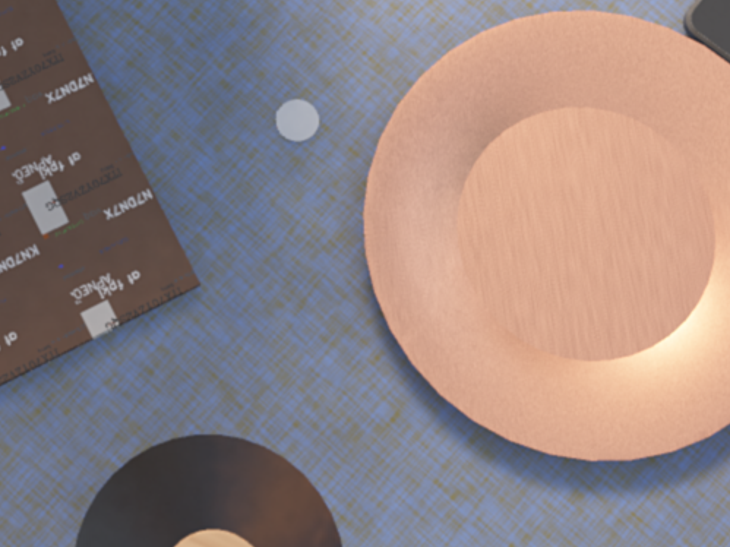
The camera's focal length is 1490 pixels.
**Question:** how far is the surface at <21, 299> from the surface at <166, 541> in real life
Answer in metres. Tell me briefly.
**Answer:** Somewhere around 0.3 m.

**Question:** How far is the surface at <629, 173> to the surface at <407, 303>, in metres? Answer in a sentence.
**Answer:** I'd say 0.132 m.

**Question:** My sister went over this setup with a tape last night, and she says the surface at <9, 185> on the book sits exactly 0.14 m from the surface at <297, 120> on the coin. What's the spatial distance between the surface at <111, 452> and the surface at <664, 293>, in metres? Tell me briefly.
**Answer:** Straight line: 0.265 m.

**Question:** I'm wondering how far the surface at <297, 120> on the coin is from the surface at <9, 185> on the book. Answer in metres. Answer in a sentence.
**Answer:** It comes to 0.14 m.

